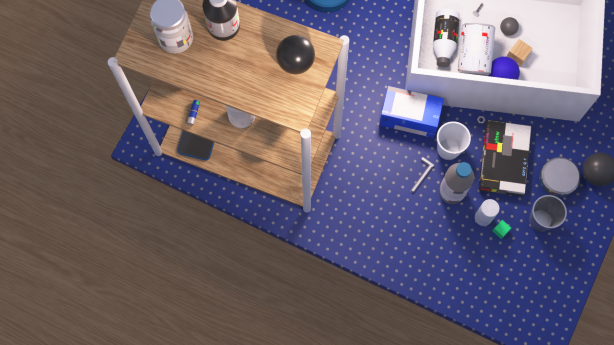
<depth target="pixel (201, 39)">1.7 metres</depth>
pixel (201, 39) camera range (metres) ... 1.7
